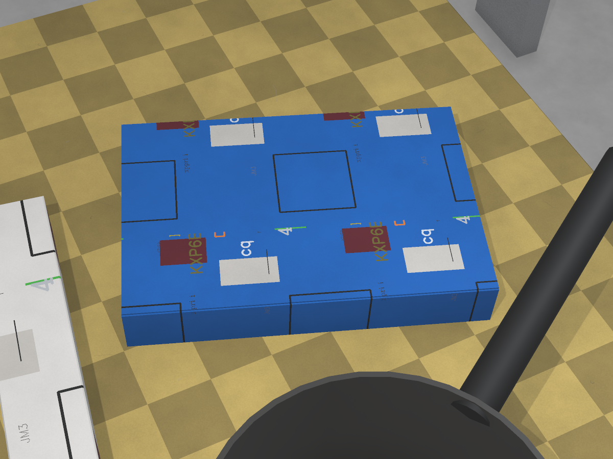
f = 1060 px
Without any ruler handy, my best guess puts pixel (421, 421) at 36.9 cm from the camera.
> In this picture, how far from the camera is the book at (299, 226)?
about 64.5 cm
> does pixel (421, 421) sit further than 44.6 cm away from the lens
yes
